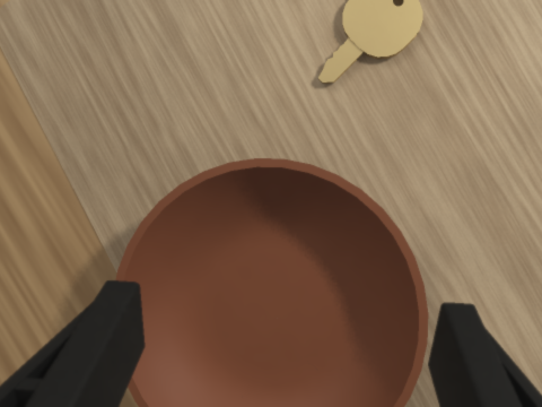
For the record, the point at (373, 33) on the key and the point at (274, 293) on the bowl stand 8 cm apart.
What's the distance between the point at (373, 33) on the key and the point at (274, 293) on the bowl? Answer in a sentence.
That's given as 8 cm.

